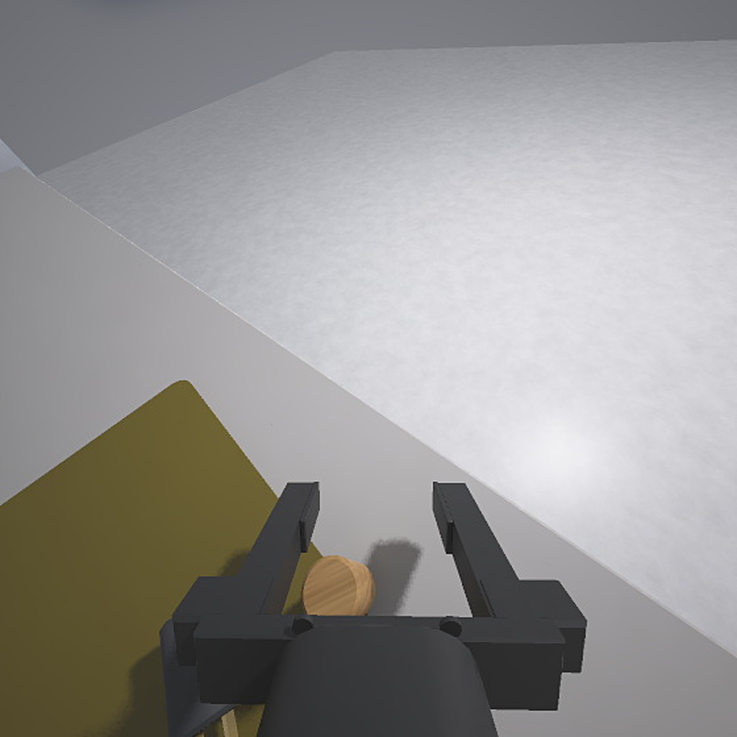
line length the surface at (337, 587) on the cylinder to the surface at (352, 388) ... 0.857 m.
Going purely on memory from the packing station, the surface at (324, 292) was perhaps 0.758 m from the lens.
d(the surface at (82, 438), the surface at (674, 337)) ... 1.339 m.
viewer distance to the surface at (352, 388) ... 0.966 m.
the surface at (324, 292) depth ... 1.26 m.
